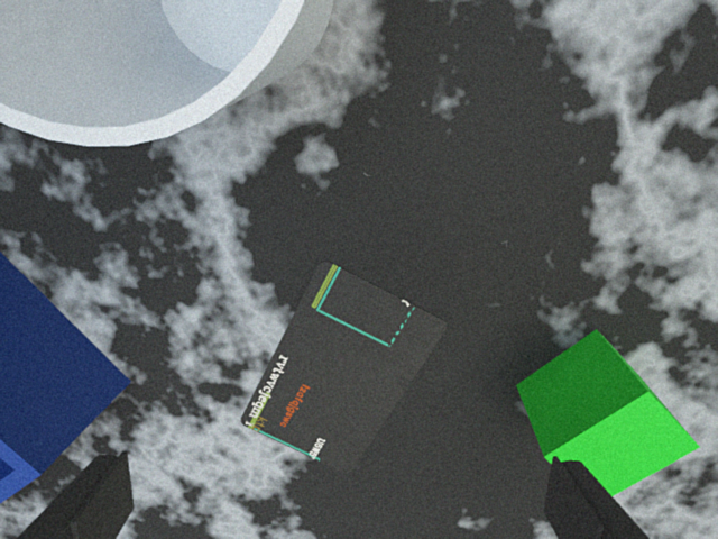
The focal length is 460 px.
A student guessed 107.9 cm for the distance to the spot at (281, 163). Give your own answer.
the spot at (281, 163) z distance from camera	15.9 cm
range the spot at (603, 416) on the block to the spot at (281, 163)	13.1 cm
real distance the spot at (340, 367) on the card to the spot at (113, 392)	9.3 cm
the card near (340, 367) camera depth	18.4 cm
